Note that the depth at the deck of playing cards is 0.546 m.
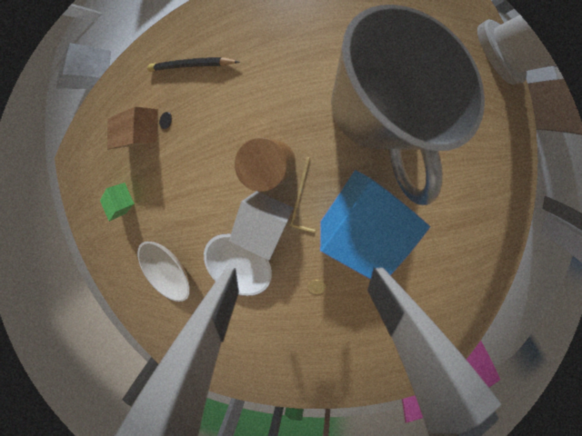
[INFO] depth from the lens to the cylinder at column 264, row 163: 0.122 m
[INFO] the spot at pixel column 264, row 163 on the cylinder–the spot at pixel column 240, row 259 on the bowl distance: 0.12 m
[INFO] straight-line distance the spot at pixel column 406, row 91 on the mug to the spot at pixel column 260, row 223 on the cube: 0.17 m
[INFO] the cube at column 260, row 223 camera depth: 0.145 m
